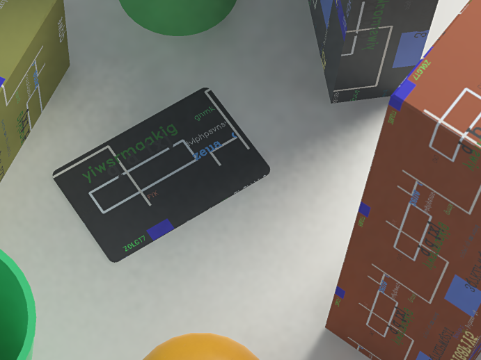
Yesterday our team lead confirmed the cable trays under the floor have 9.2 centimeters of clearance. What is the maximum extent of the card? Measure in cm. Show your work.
Depth ≈ 67.0 cm
Edges: (81, 219), (239, 127)
Span in the image = √((239 − 81)² + (219 − 127)²) = 183 px
Focal length ≈ 1470 px
Physical span = depth × span in the image ÷ focal length = 67.0 × 183 ÷ 1470 = 8.3 cm
